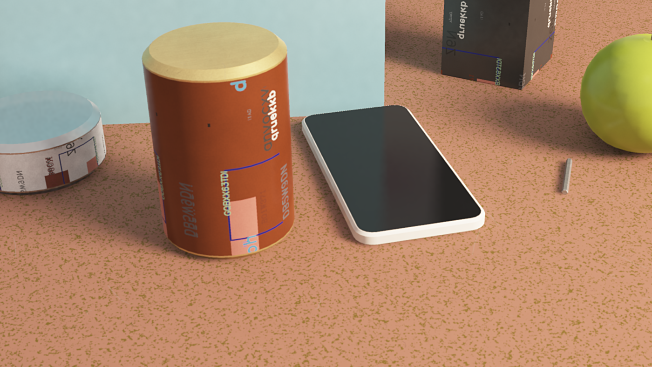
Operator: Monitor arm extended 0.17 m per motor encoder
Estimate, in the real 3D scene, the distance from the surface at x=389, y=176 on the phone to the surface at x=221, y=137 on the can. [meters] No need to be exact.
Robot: 0.14 m
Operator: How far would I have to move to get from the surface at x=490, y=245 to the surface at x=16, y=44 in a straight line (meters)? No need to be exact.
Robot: 0.34 m
